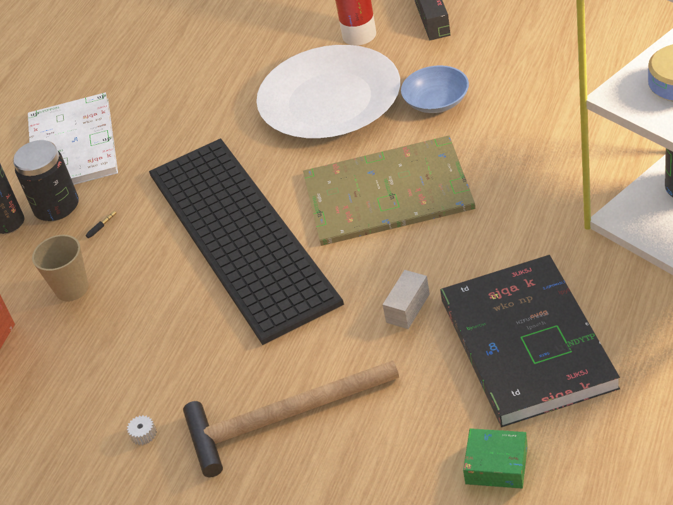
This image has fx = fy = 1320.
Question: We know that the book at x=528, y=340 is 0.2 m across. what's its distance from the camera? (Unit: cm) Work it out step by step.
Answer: True size = 20.0 cm (from the question)
Opposite edges: (472, 366), (583, 314)
Apparent size = √((583 - 472)² + (366 - 314)²) = 123 px
Distance from the camera = focal length × true size / apparent size = 1320 × 20.0 / 123 = 214.6 cm
